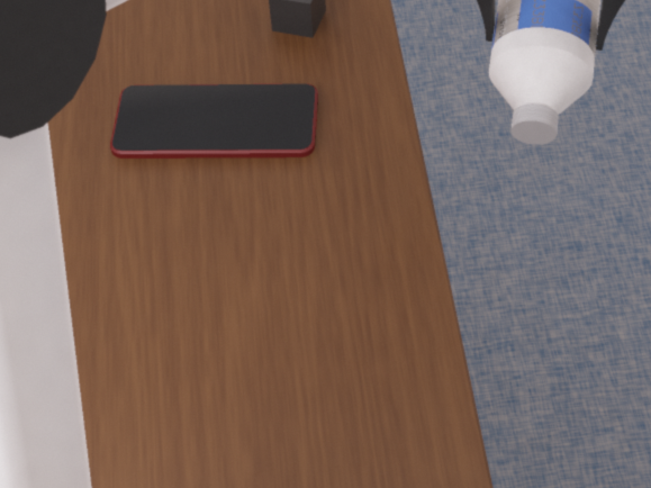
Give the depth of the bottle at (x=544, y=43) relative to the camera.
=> Approximately 86.1 cm
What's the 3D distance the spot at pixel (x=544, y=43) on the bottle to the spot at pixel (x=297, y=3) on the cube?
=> Approximately 25.6 cm
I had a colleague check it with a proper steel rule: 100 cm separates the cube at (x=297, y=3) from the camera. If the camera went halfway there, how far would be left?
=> 50 cm
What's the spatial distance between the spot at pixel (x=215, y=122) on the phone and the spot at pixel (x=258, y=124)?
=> Approximately 3.1 cm
